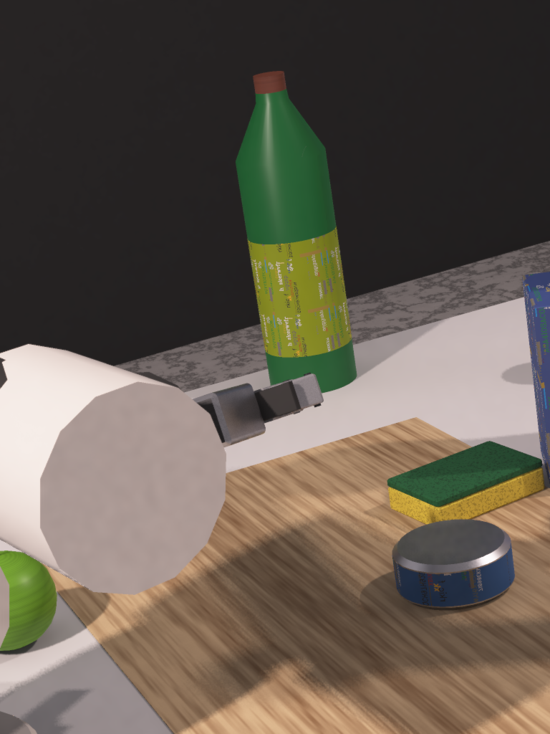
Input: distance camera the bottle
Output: around 64.5 in
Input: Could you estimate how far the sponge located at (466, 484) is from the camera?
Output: around 52.6 in
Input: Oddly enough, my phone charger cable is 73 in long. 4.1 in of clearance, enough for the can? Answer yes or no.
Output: yes
